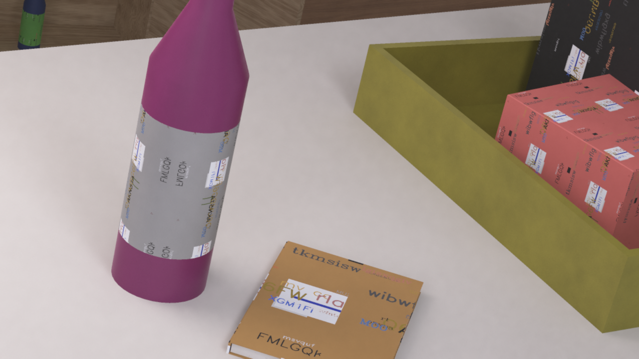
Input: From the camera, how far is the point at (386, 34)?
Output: about 1.95 metres
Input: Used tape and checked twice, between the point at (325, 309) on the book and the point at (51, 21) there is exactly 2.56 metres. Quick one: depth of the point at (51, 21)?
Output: about 3.84 metres
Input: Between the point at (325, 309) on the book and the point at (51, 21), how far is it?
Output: 2.56 metres
